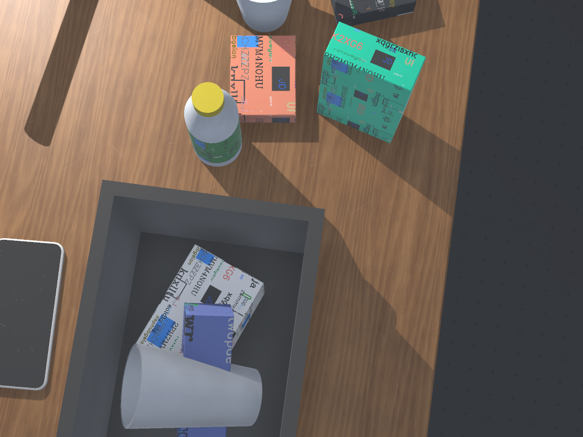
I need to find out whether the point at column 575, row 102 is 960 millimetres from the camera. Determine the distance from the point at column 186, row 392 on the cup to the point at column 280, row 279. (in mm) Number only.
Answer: 208
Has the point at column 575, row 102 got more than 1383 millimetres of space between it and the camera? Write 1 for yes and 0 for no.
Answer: 1
